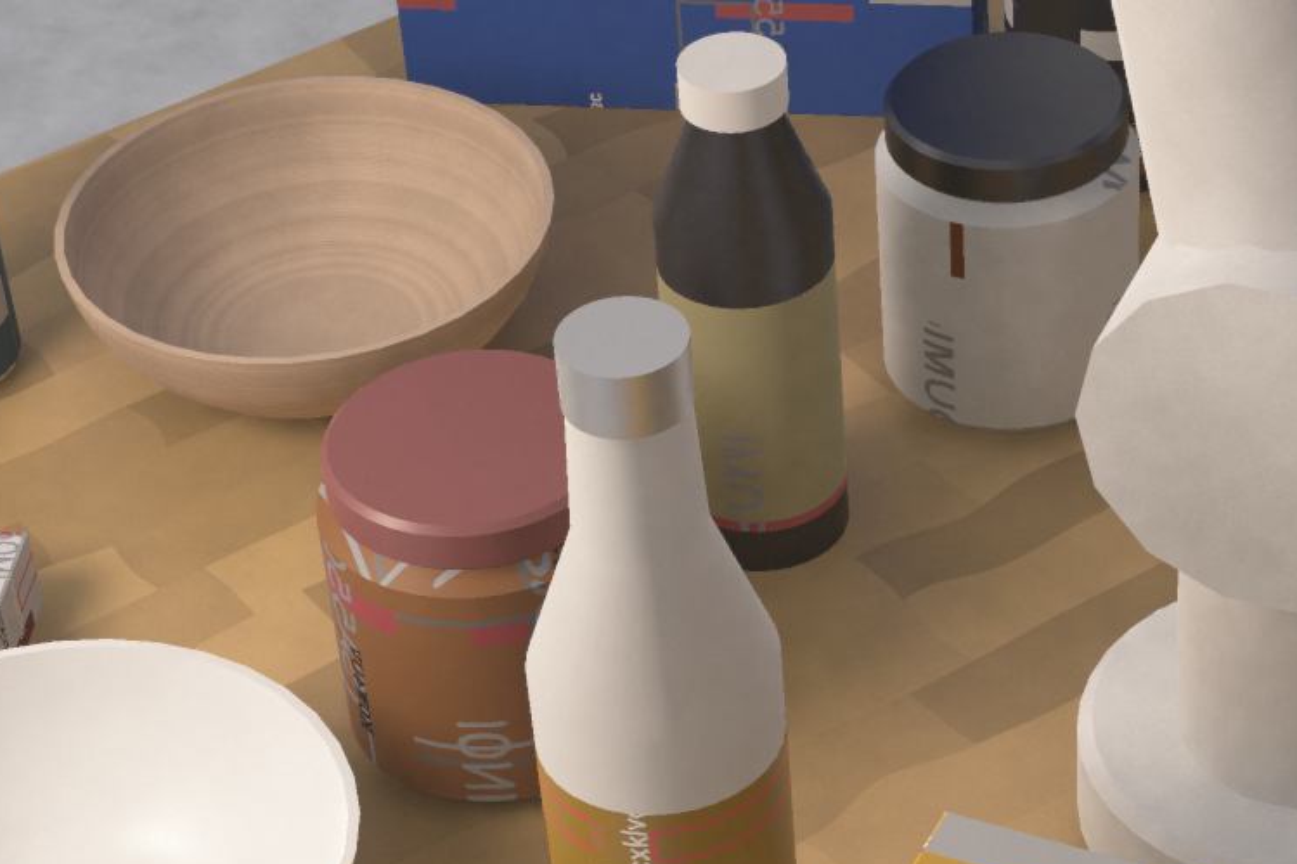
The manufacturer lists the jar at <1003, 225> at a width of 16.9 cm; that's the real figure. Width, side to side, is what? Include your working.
Physical size ~ 16.9 cm (as stated)
So the width is 16.9 cm.
